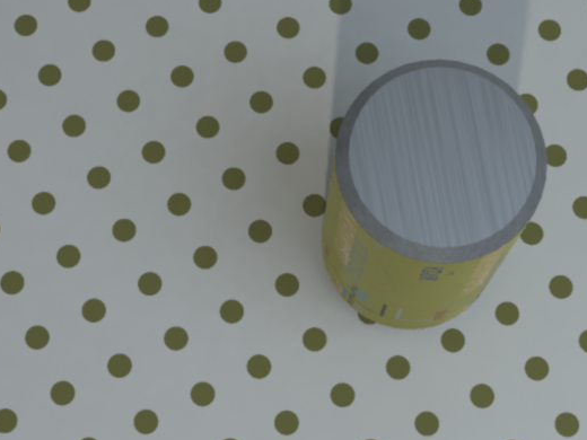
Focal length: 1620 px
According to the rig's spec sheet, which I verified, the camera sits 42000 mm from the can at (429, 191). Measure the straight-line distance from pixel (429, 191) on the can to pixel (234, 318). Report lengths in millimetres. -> 138 mm.
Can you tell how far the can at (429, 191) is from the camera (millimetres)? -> 42000 mm can't be right. It looks like about 497 mm.
